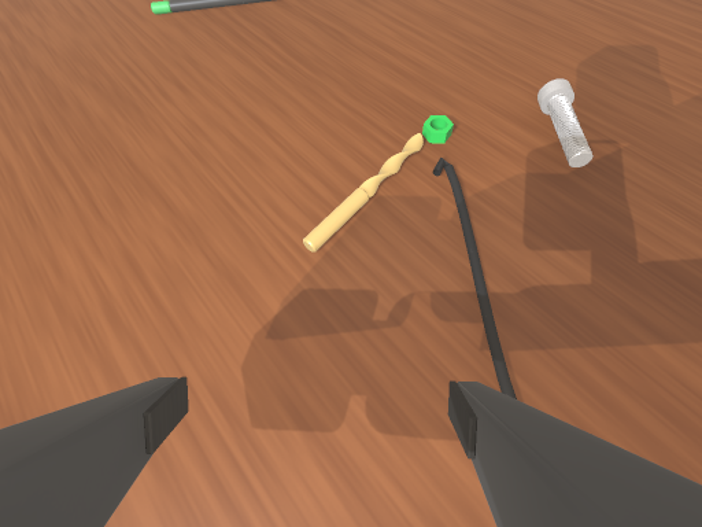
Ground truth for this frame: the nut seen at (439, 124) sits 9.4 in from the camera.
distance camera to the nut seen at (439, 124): 9.4 in
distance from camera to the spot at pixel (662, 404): 6.1 in
